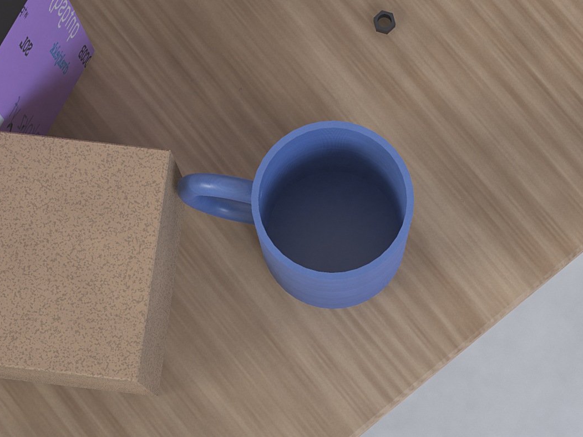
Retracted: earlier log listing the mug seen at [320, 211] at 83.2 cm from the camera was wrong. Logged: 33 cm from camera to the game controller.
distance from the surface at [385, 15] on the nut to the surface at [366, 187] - 8.7 cm
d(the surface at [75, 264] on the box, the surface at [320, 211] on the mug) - 13.1 cm
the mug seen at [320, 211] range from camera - 71.7 cm
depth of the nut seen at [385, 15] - 73.6 cm
